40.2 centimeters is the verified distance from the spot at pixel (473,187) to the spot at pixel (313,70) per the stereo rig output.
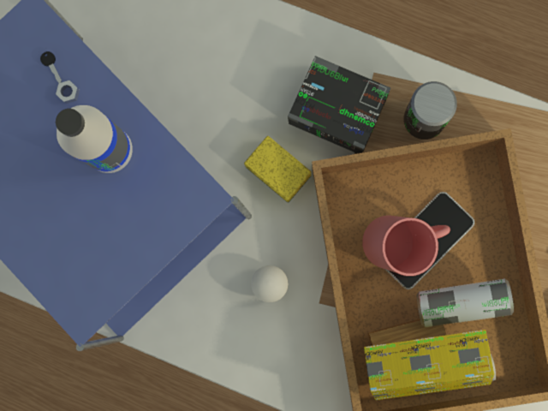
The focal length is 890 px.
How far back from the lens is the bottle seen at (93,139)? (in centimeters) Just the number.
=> 133.7
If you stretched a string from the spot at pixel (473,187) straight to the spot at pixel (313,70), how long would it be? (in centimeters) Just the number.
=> 40.2
